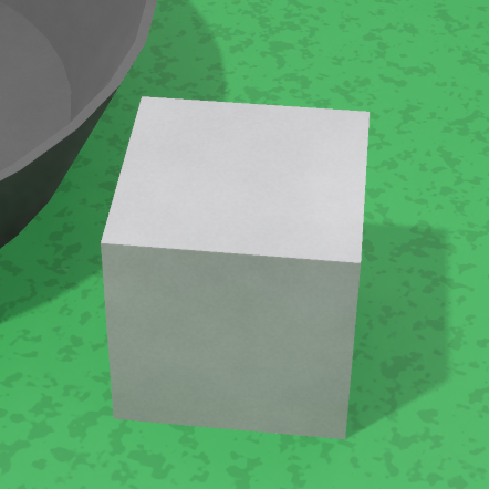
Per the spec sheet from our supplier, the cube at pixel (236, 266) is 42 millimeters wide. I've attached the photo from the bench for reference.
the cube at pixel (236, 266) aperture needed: 42 millimeters.
